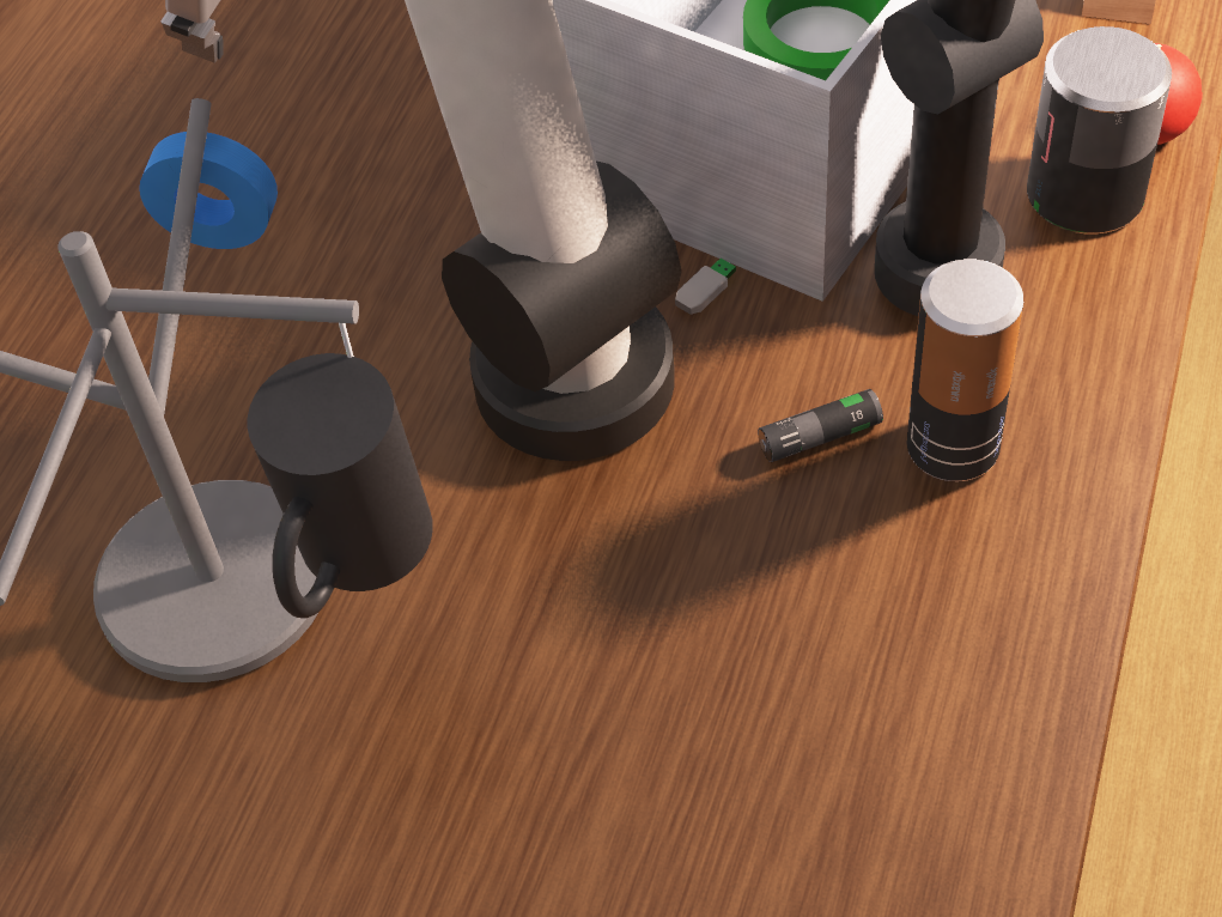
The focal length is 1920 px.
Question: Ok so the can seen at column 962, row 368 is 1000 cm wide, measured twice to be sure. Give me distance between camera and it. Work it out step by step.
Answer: 1000 cm can't be right, so I'll go by the picture.
Real size ~ 5.1 cm
Edges: (915, 365), (1011, 375)
Size in pixels = sqrt((1011 - 915)**2 + (375 - 365)**2) = 97 px
Depth = focal length * real size / size in pixels = 1920 * 5.1 / 97 = 100.9 cm
